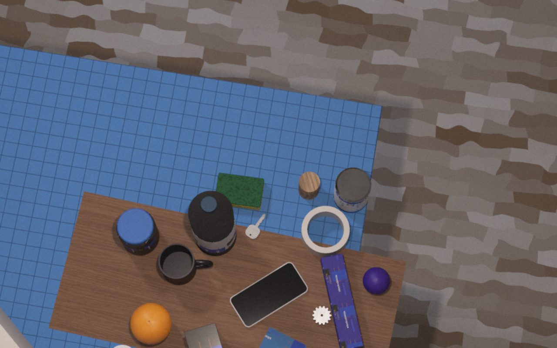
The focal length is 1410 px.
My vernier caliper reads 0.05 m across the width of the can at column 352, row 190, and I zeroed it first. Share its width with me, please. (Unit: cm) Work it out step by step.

Physical size ≈ 5.0 cm (from the question)
Answer: 5.0 cm
